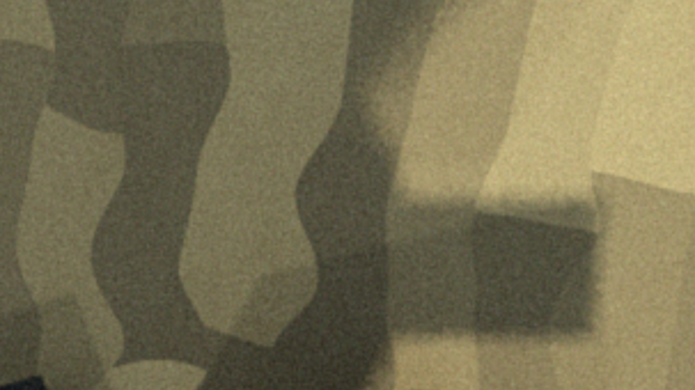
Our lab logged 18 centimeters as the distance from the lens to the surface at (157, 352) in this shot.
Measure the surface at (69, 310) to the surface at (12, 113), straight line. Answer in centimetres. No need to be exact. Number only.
4

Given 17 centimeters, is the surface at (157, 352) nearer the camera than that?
no

